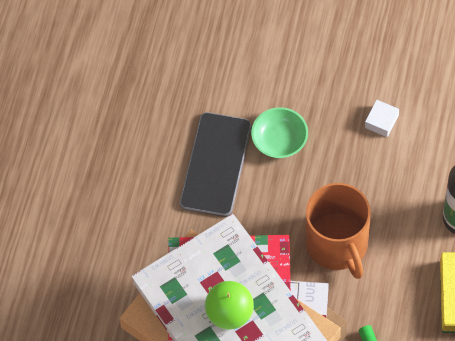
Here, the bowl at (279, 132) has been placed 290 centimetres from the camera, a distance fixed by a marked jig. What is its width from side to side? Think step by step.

Depth ≈ 290.0 cm, as given
Opposite edges: (251, 132), (307, 132)
Size in pixels = 307 - 251 = 56 px
Focal length ≈ 2060 px
True size = depth × size in pixels / focal length = 290.0 × 56 / 2060 = 7.9 cm
